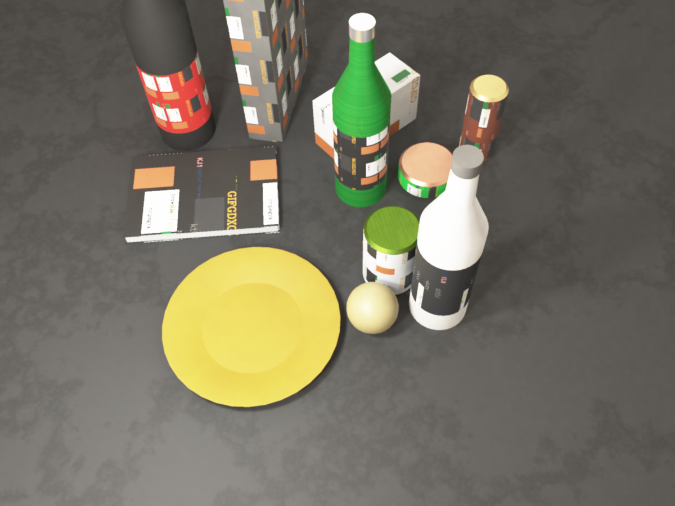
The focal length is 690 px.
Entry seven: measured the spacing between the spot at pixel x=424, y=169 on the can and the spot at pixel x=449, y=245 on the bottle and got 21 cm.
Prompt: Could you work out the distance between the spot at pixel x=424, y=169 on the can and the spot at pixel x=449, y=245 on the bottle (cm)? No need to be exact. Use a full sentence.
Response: The straight-line distance between the spot at pixel x=424, y=169 on the can and the spot at pixel x=449, y=245 on the bottle is 21 cm.

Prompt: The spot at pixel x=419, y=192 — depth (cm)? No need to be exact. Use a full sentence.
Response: The camera is separated from the spot at pixel x=419, y=192 by 74 cm.

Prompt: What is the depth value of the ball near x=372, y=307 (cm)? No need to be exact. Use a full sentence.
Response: Relative to the camera, the ball near x=372, y=307 sits at a depth of 63 cm.

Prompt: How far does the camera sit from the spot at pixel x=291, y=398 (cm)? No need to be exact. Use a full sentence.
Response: The spot at pixel x=291, y=398 has a depth from the camera of 63 cm.

